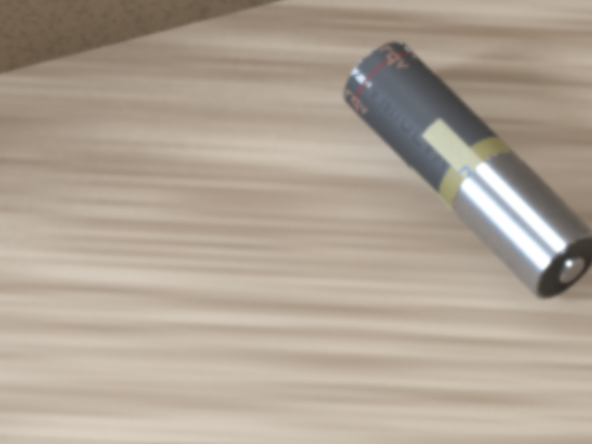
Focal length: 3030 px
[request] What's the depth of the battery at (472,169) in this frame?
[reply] 635 millimeters
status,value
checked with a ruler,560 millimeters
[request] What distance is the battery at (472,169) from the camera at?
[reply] 560 millimeters
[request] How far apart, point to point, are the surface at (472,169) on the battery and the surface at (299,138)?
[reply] 40 millimeters
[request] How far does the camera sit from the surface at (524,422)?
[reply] 547 millimeters
